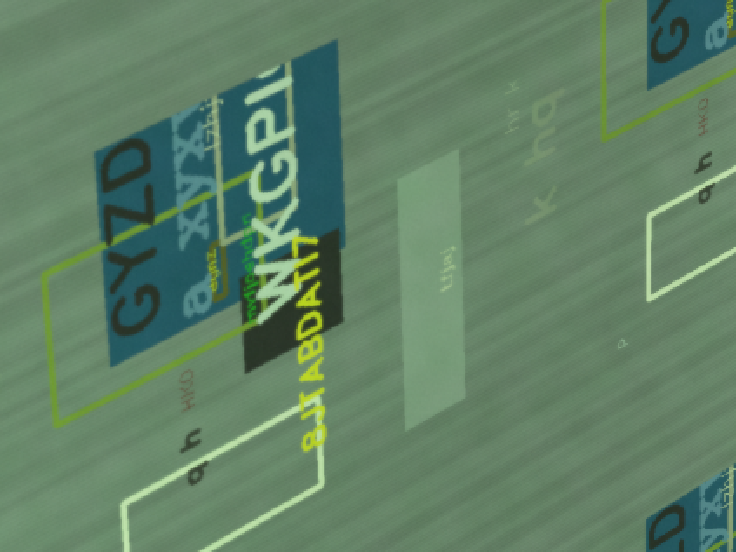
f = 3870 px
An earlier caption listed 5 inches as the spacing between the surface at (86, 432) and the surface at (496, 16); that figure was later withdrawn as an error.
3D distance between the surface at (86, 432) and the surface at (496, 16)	3 inches
